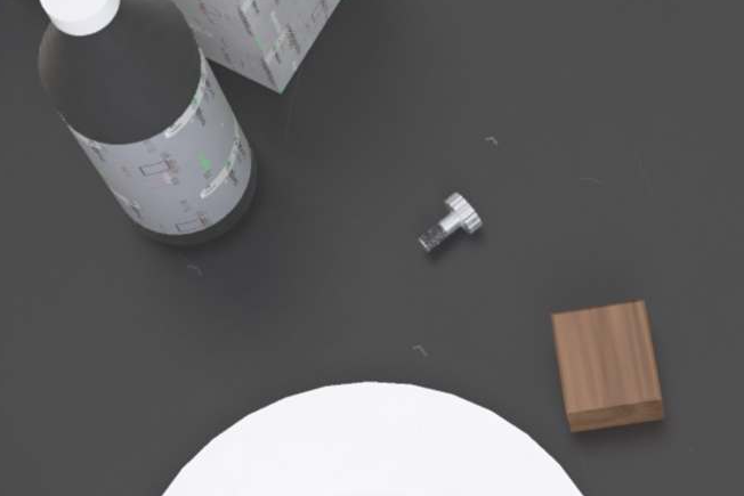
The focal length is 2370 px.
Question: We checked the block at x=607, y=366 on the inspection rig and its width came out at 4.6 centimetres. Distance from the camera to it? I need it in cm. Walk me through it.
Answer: True size = 4.6 cm (your figure)
Endpoints: (561, 373), (654, 358)
Size in pixels = √((654 − 561)² + (373 − 358)²) = 94 px
Depth = focal length × true size / size in pixels = 2370 × 4.6 / 94 = 116.0 cm
